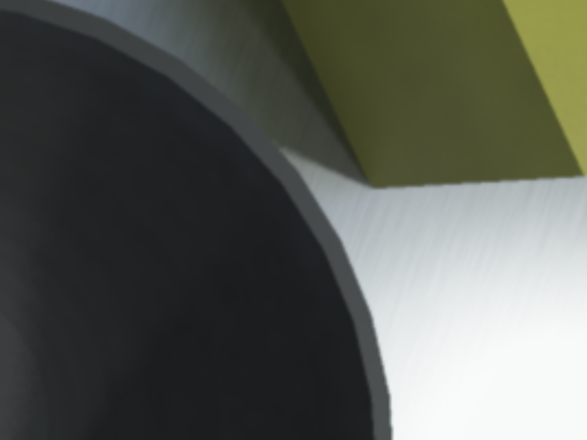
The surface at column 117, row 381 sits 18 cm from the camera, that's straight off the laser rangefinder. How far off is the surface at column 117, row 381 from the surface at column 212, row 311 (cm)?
2 cm
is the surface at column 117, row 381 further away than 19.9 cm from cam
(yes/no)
no
